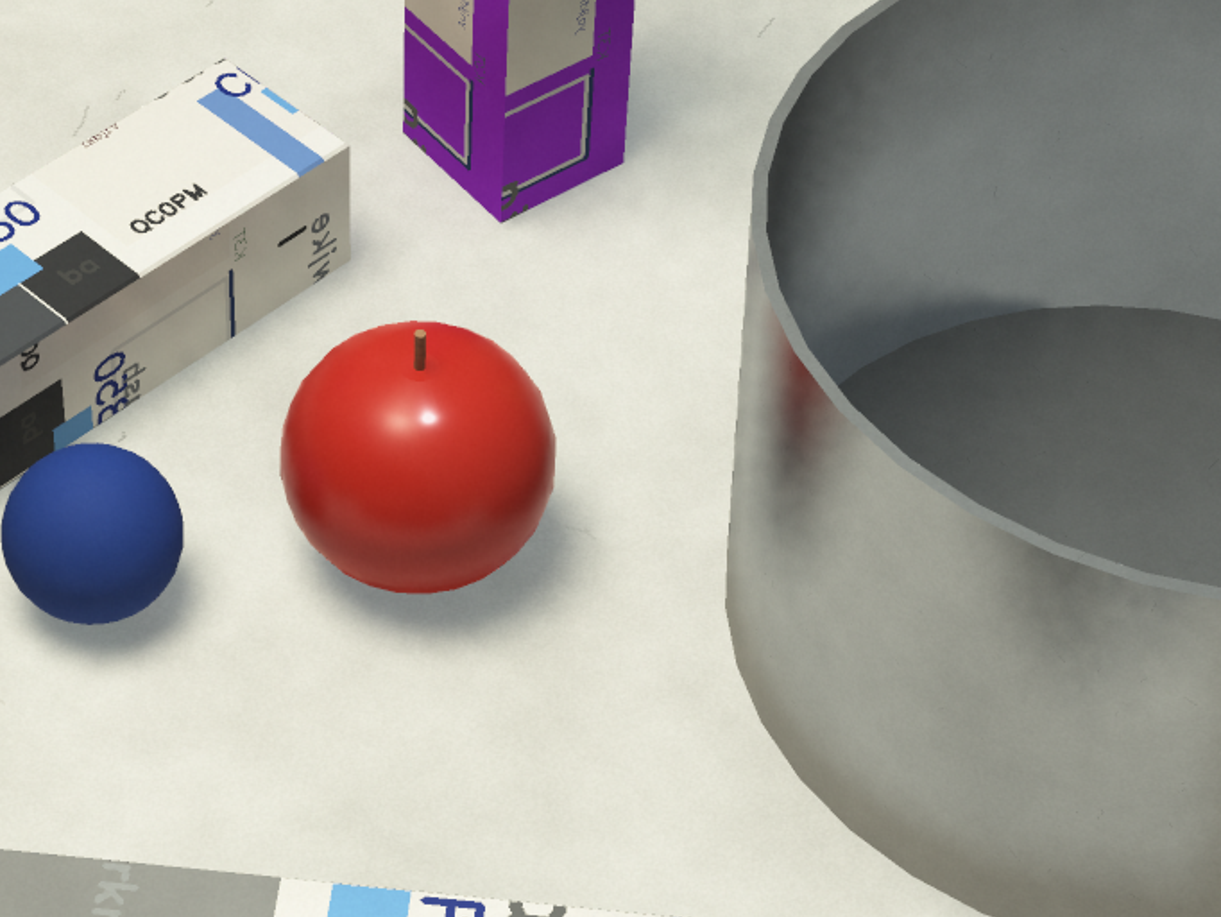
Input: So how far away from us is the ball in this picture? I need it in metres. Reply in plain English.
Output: 0.761 metres from the camera.
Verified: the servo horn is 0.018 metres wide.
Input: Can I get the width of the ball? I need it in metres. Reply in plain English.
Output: 0.039 metres
